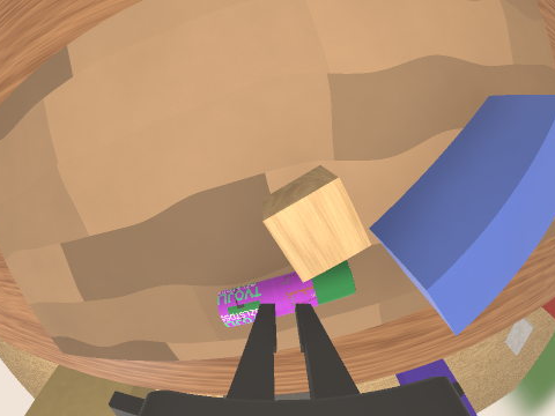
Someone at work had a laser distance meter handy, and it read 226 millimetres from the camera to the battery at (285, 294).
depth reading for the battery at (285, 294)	226 millimetres
